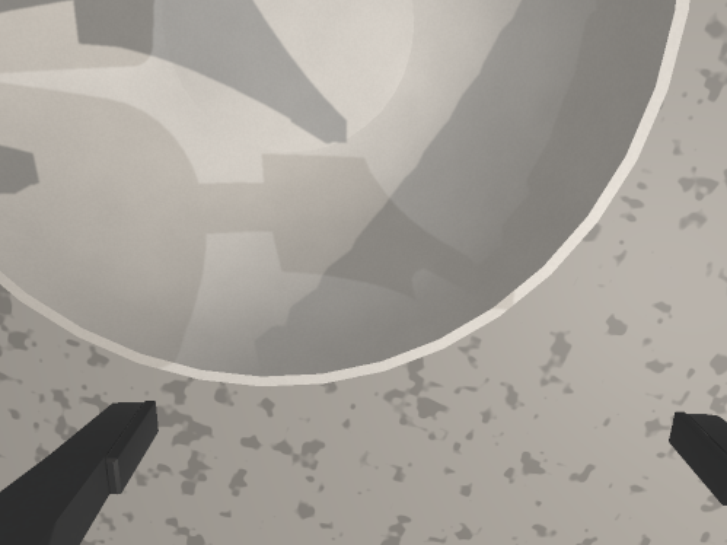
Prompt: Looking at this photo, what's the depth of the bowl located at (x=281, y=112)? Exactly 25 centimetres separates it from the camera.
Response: 25 centimetres.

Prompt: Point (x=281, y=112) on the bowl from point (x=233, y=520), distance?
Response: Approx. 23.6 centimetres.

